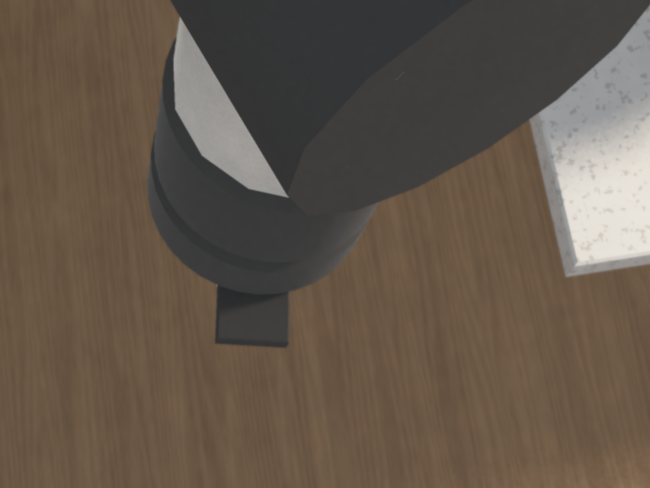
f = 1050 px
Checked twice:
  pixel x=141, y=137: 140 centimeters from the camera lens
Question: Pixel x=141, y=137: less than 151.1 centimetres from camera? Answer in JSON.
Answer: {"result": true}

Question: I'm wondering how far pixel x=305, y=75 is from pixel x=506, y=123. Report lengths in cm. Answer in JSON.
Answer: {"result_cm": 6.4}

